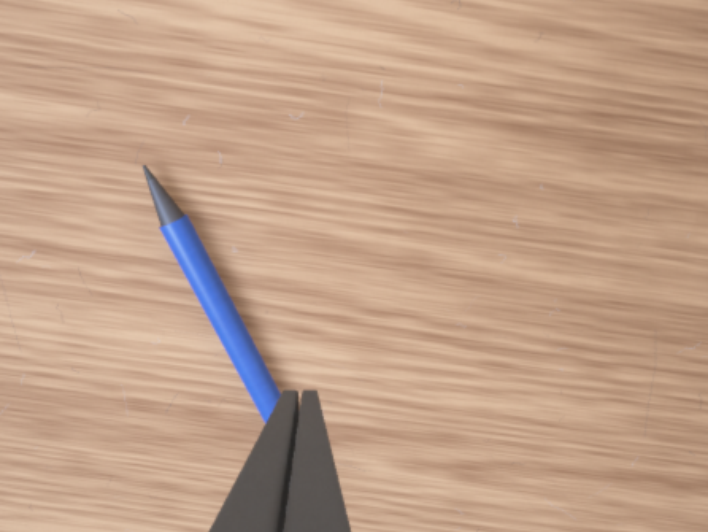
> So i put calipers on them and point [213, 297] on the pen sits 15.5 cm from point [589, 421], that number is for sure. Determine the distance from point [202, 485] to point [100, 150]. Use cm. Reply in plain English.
14.3 cm
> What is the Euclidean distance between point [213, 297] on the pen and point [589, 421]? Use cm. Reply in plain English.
Using the given value, 15.5 cm.
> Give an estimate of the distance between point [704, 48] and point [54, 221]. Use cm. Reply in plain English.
Straight line: 22.5 cm.
